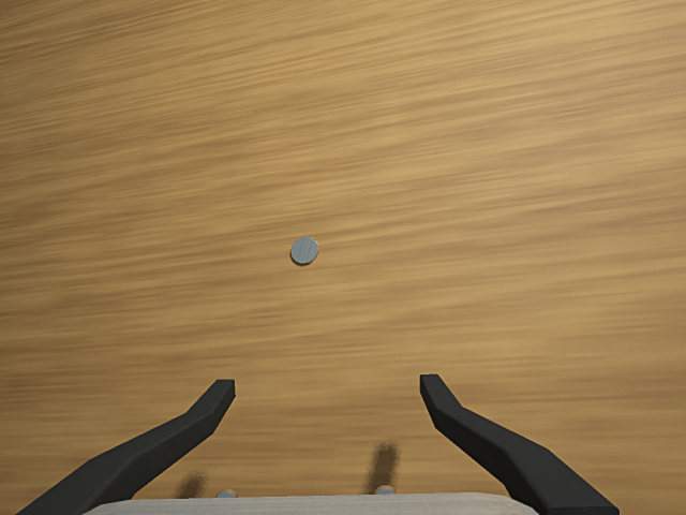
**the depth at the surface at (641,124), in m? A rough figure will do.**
0.21 m

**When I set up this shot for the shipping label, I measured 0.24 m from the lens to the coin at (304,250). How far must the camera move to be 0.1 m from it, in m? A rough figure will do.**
0.14 m

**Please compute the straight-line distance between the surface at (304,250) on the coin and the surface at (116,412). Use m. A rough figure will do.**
0.16 m

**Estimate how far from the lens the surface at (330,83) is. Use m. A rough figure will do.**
0.28 m

